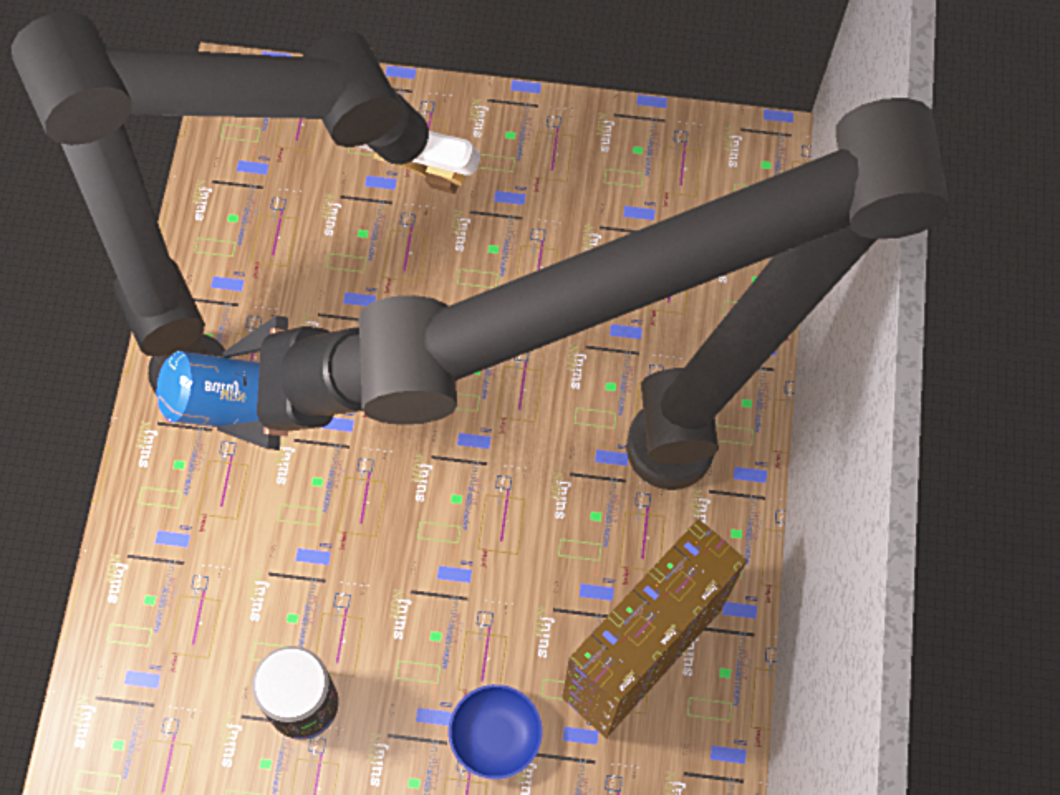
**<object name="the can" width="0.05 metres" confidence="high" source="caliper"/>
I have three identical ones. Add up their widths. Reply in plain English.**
Going by the figure you gave, it's 0.15 metres.

